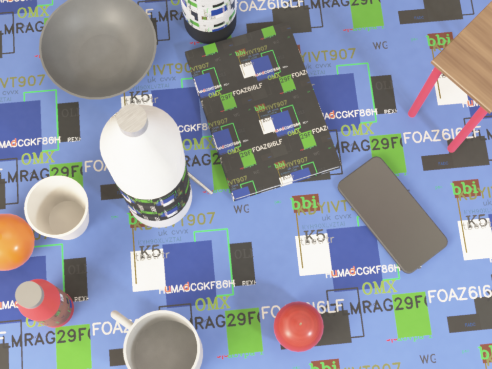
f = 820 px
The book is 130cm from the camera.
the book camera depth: 130cm
